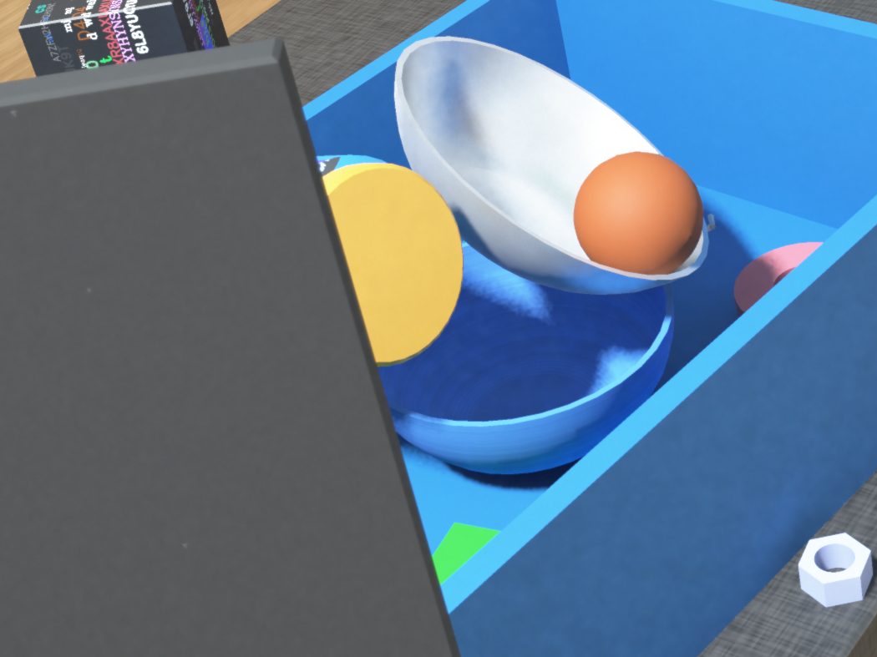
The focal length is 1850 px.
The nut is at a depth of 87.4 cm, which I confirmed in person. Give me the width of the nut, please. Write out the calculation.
Depth = 87.4 cm (as stated)
Edges: (800, 577), (871, 563)
Size in pixels = sqrt((871 - 800)**2 + (577 - 563)**2) = 72 px
Physical size = depth * size in pixels / focal length = 87.4 * 72 / 1850 = 3.4 cm
